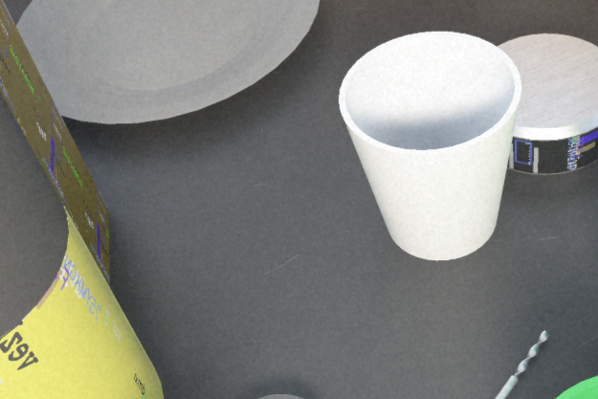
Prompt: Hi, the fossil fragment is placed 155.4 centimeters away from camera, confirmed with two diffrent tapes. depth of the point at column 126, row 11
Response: The distance between the lens and the point at column 126, row 11 is 66.8 centimeters.

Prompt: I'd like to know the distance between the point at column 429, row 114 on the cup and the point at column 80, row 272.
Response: The direct distance between the point at column 429, row 114 on the cup and the point at column 80, row 272 works out to 22.6 centimeters.

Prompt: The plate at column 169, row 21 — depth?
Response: Measured from the camera, the plate at column 169, row 21 is 65.1 centimeters away.

